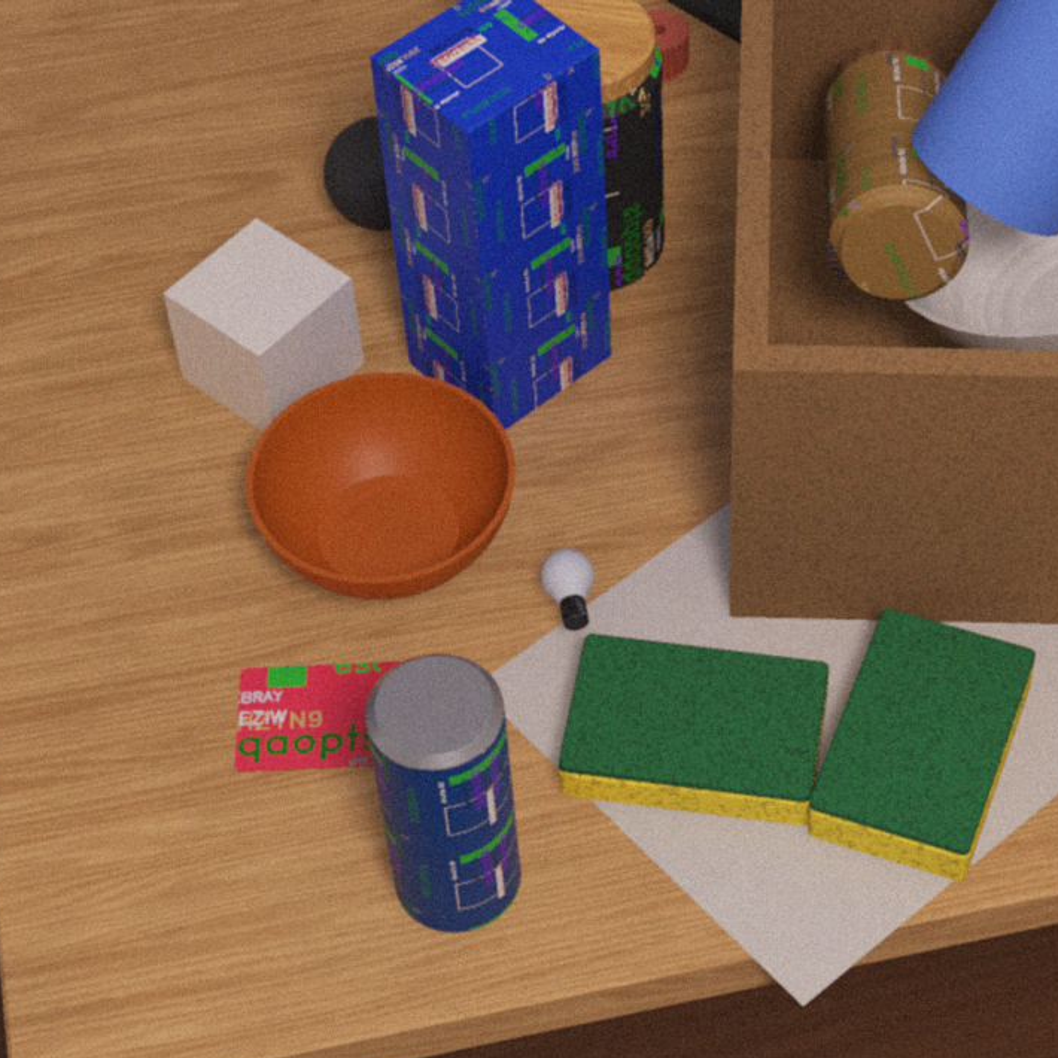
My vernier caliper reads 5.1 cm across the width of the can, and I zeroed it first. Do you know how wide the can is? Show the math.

True size = 5.1 cm (as stated)
No estimate is needed, so the answer is 5.1 cm.
